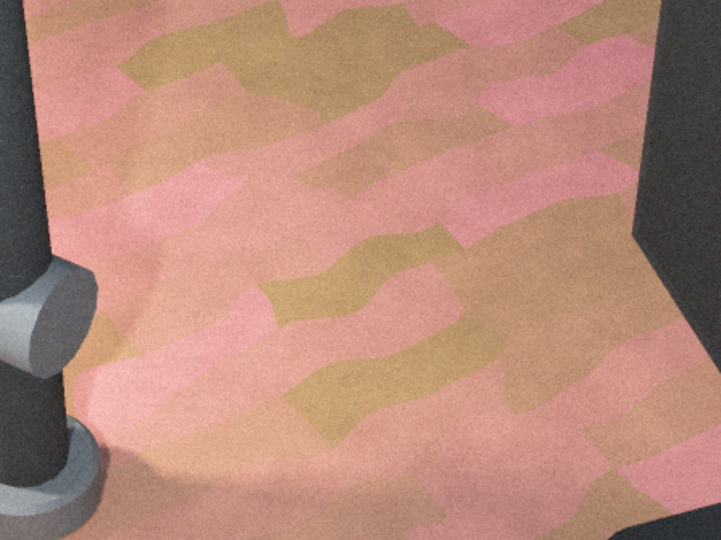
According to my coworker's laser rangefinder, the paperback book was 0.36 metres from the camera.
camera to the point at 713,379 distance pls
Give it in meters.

Maybe 1.7m.

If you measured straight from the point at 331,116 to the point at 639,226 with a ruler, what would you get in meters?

Around 0.34m.

